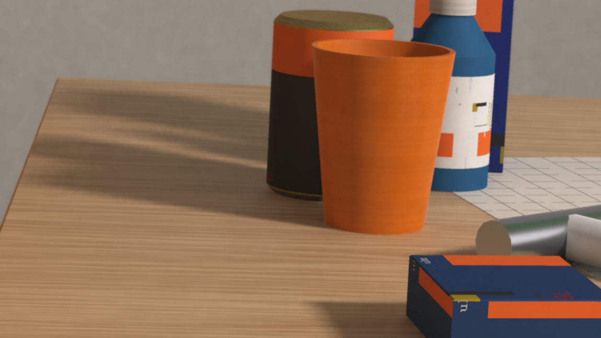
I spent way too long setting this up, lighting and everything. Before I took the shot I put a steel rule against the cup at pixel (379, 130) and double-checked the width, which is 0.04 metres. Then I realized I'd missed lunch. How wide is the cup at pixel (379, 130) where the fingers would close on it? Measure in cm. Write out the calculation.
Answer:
Real size: about 4.0 cm (as stated)
There's nothing to calculate: the width is 4.0 cm.
